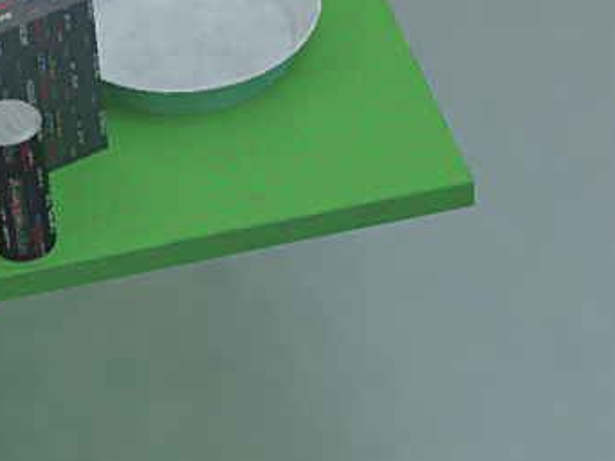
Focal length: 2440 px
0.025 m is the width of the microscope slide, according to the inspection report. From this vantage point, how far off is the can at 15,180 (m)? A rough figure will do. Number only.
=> 1.9
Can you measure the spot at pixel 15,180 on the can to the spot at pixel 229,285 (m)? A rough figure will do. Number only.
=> 0.9
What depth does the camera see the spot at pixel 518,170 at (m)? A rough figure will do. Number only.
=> 2.9
